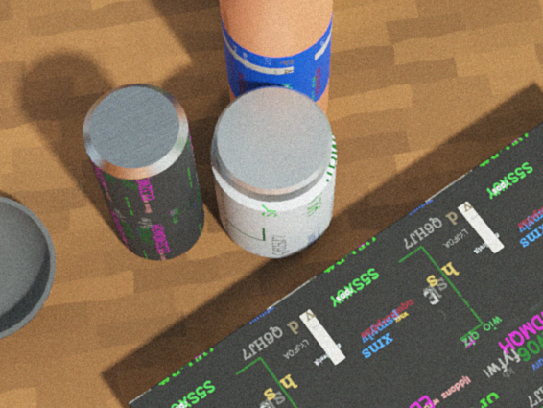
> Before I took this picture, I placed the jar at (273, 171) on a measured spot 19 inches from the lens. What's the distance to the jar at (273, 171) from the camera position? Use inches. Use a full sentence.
The range from the camera to the jar at (273, 171) is 19 inches.
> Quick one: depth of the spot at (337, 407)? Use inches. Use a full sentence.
The range from the camera to the spot at (337, 407) is 19.1 inches.
